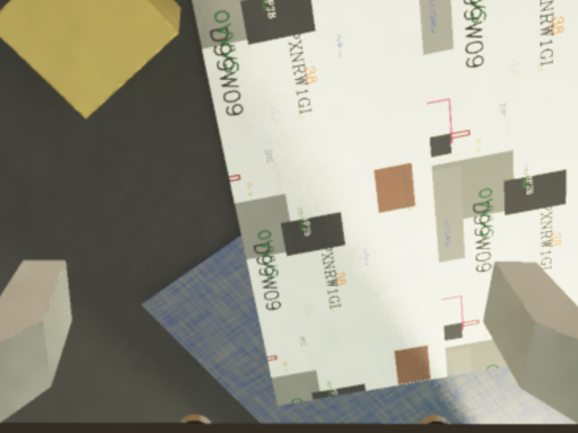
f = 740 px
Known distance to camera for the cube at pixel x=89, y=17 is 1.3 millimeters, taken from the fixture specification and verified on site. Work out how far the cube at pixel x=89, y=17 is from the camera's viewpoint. I think there's been a mix-up: it looks like 240 millimeters, not 1.3 millimeters.
